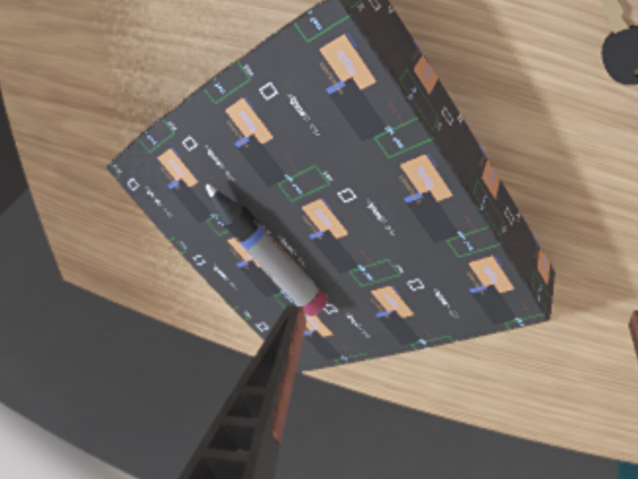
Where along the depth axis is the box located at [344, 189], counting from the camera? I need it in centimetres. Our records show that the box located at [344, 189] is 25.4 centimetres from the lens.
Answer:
25.4 centimetres.
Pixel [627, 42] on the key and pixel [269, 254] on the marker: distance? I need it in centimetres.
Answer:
19.2 centimetres.
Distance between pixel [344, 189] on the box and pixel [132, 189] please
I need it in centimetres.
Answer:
13.4 centimetres.
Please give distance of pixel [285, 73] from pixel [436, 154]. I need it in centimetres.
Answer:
7 centimetres.
